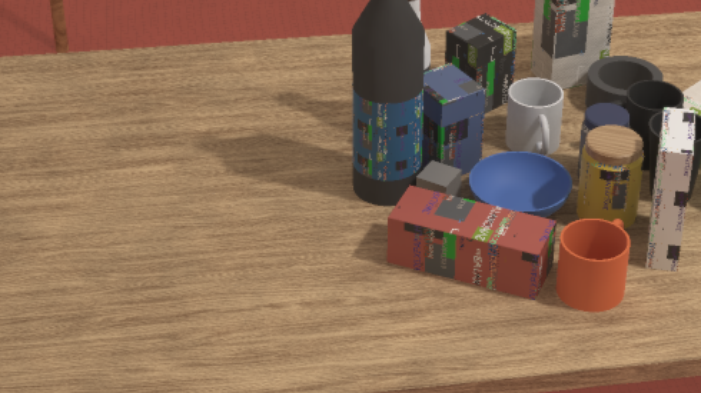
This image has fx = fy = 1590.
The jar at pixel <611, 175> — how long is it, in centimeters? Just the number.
12
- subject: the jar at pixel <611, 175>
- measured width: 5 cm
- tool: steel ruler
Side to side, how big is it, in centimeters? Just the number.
5
